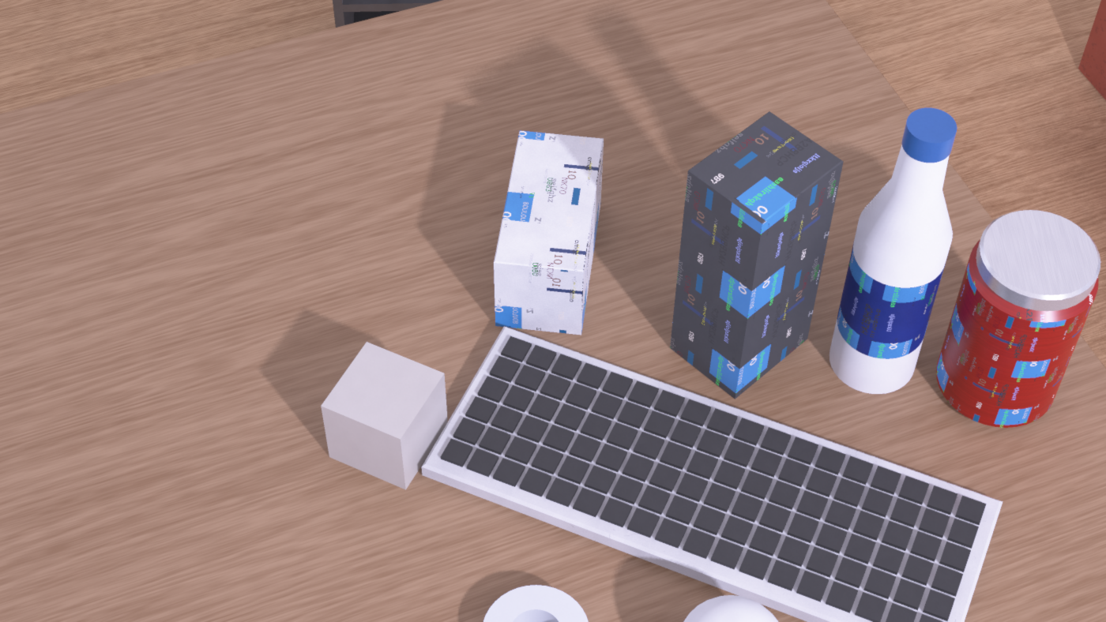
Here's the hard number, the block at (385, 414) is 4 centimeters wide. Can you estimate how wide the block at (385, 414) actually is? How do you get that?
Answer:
True size ≈ 4.0 cm (as stated)
Answer: 4.0 cm
